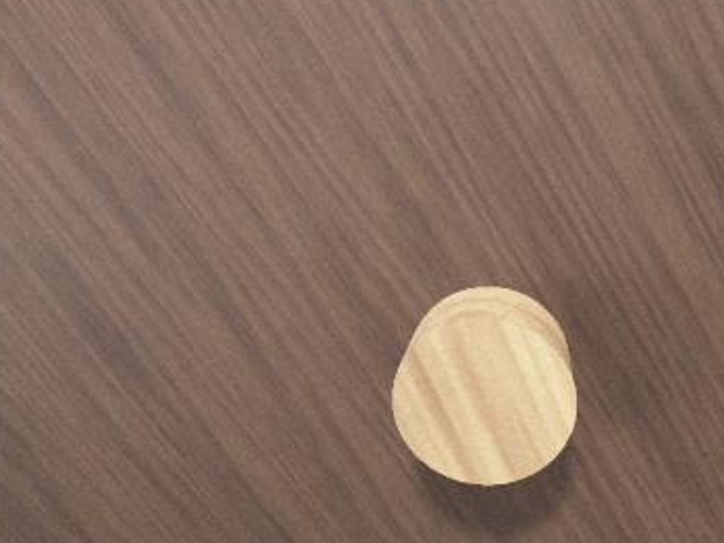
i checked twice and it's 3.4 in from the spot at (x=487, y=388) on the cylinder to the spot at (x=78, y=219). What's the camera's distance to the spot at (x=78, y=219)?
5.3 in
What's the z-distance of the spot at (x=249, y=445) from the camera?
5.5 in
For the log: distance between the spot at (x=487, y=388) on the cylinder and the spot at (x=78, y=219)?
3.4 in
